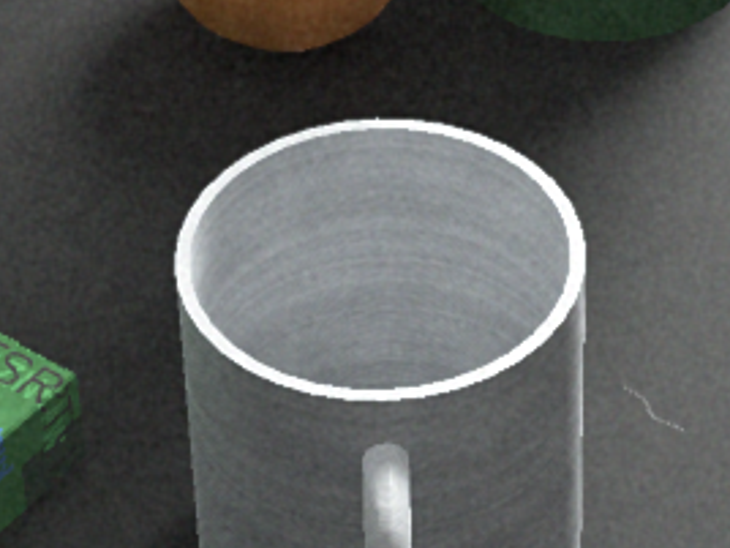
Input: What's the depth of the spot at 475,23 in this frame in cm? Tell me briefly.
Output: The camera is 106.3 cm from the spot at 475,23.
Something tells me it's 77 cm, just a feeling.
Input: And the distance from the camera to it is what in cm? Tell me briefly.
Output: I'd say 106.3 cm.
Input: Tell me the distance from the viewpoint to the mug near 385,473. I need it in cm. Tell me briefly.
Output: 82.6 cm.
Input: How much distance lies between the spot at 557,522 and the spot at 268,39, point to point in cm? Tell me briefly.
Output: Looks like 20.2 cm.
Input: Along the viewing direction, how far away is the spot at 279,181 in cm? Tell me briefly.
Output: Roughly 89.1 cm from the viewpoint.
